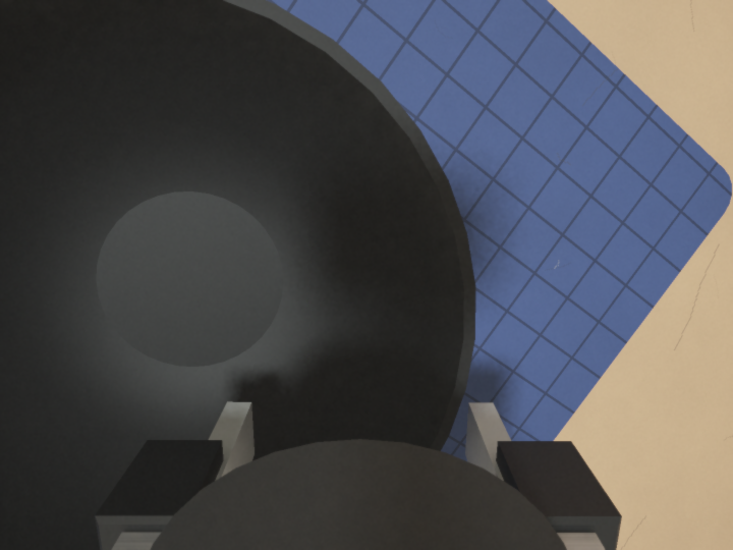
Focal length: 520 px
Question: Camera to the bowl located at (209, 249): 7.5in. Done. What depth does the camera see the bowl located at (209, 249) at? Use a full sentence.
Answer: The camera sees the bowl located at (209, 249) at a depth of 7.5in.

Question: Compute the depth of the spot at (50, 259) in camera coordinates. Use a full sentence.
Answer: Measured from the camera, the spot at (50, 259) is 7in away.

